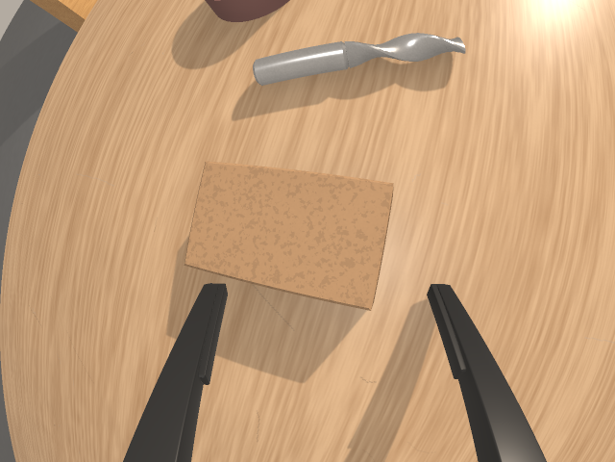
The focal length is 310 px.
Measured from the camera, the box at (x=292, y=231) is 97 millimetres away.
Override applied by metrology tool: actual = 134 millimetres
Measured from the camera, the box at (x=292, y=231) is 134 millimetres away.
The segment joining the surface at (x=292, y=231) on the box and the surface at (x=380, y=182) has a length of 42 millimetres.
